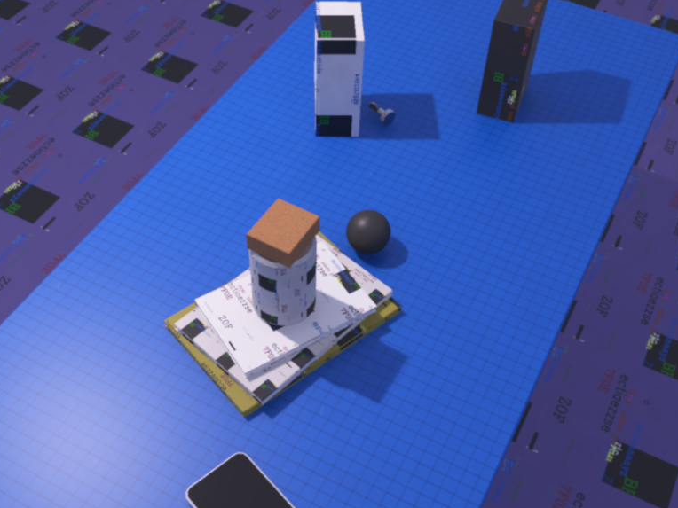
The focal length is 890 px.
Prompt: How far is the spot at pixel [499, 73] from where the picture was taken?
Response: around 1.263 metres

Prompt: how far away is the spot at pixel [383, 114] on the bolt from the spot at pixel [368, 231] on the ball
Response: around 0.26 metres

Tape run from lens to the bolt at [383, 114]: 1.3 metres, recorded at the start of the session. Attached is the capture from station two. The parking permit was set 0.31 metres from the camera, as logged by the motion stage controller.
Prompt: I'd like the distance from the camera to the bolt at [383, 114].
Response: 1.3 metres

